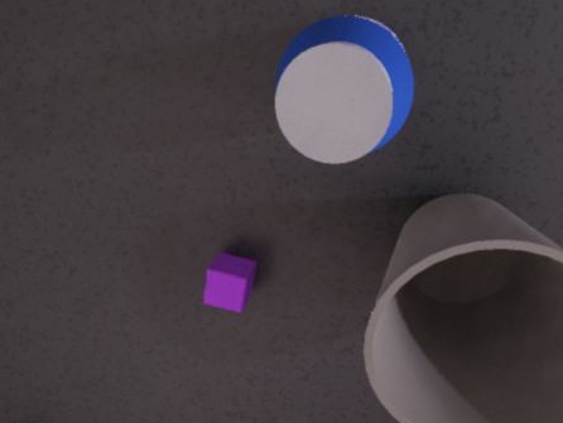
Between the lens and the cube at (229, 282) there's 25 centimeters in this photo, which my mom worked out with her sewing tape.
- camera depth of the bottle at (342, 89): 13 centimeters
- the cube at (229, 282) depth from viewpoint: 25 centimeters
